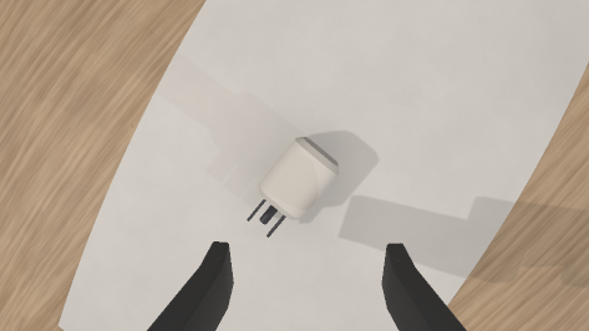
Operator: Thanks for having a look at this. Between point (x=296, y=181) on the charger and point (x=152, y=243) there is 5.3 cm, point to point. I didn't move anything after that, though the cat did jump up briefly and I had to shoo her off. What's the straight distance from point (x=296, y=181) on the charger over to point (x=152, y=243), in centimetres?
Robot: 5.3 cm
